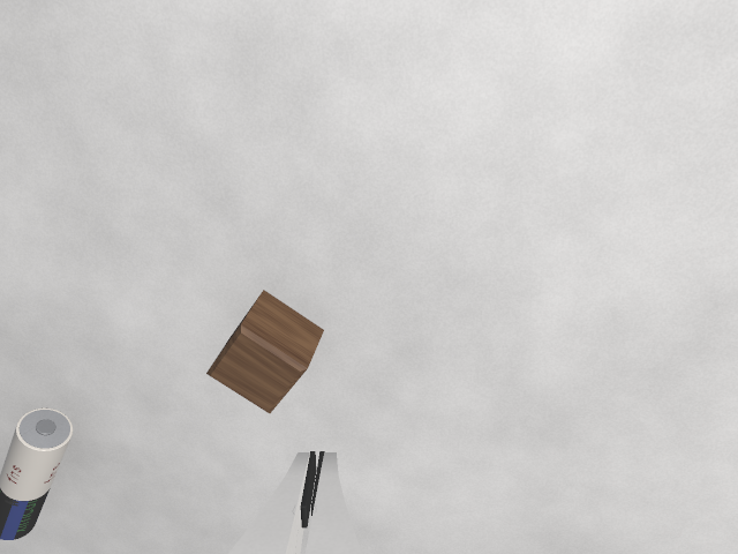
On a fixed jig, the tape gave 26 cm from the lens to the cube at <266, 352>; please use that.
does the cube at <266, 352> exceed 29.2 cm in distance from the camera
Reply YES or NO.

NO

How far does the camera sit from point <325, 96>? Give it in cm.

23.8

